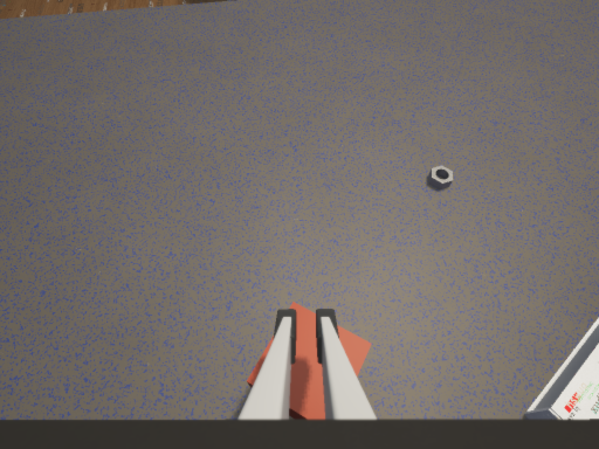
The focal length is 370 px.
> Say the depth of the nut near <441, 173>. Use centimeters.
Around 29.4 cm.
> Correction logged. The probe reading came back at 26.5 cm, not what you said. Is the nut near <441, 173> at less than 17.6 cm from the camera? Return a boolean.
False
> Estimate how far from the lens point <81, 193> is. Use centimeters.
Around 25.7 cm.
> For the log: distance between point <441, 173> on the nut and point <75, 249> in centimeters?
Around 25.1 cm.
